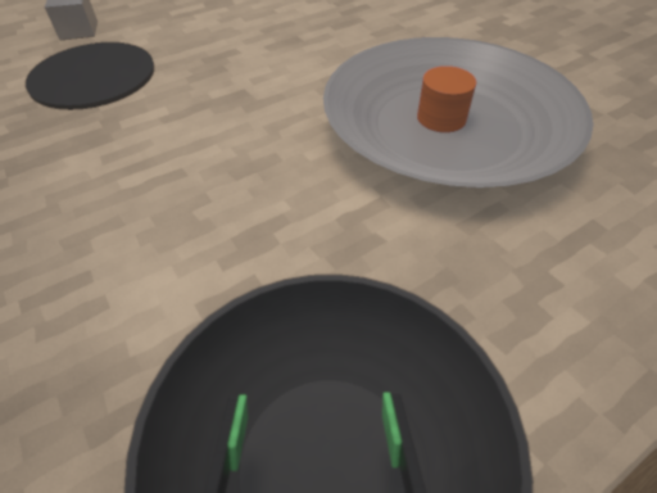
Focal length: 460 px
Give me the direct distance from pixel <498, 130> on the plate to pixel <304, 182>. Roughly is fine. That's roughly 13 cm.
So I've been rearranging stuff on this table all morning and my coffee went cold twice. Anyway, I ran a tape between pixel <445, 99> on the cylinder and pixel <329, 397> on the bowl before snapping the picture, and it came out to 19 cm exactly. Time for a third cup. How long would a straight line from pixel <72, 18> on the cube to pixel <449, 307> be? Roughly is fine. 38 cm
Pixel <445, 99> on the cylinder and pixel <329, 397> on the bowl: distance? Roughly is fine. I get 19 cm.
